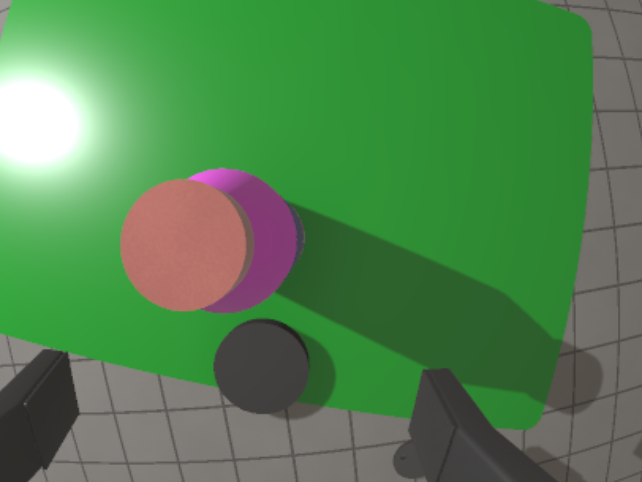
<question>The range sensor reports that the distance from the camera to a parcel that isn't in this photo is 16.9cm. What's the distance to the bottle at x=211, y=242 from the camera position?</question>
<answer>9.8cm</answer>
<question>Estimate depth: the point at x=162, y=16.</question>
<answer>23.9cm</answer>
